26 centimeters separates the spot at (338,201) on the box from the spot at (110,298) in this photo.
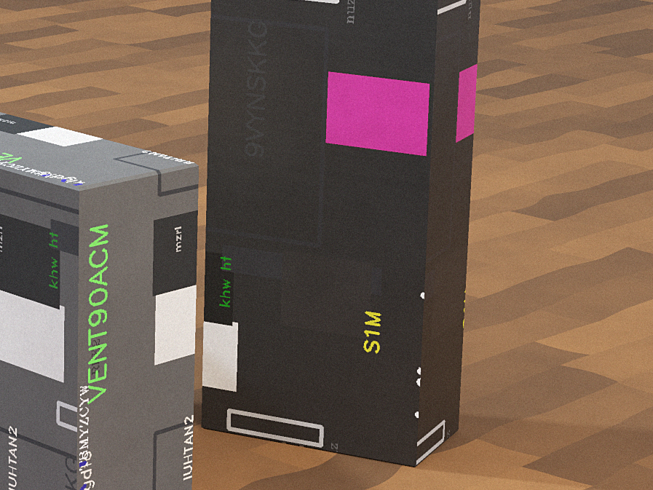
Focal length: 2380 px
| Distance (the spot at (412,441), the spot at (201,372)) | 12.6 centimeters. |
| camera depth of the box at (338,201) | 82.9 centimeters. |
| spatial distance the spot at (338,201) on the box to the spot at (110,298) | 26 centimeters. |
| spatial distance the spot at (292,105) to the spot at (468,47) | 6.5 centimeters. |
